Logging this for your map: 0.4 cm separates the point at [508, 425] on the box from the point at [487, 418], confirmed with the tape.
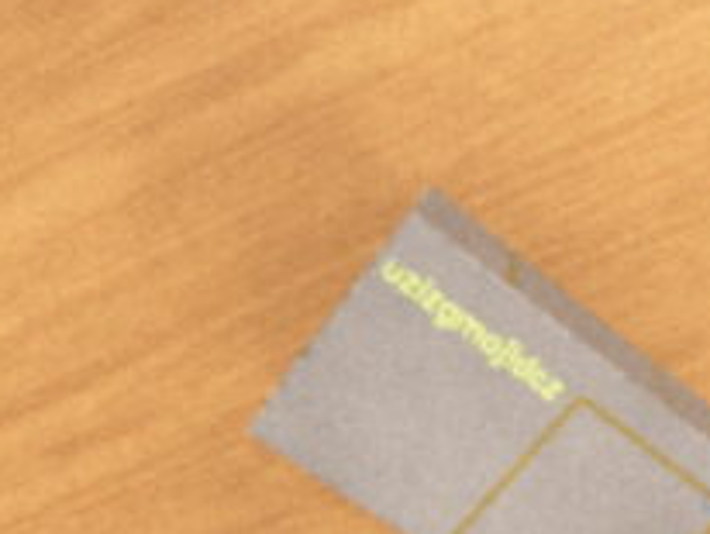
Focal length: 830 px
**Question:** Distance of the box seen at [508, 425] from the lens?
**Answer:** 14.6 cm

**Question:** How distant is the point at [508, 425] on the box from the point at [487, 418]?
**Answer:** 0.4 cm

